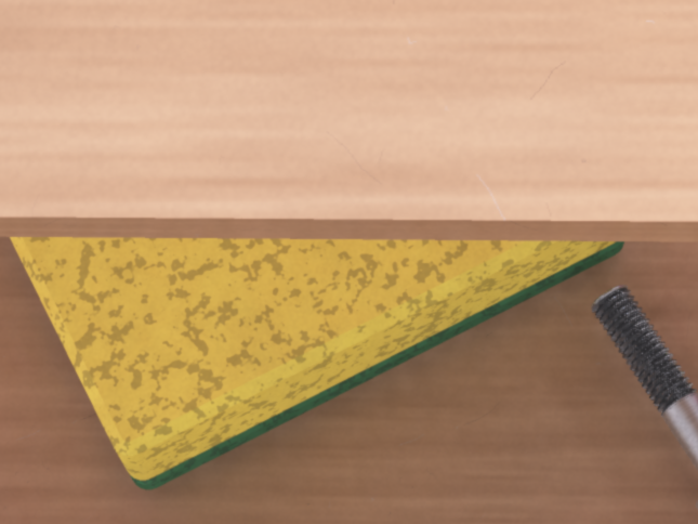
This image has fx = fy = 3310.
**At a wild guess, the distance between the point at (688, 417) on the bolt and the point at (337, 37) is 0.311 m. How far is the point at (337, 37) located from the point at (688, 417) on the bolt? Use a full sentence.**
Measured in 3D, the distance from the point at (688, 417) on the bolt to the point at (337, 37) is 0.252 m.

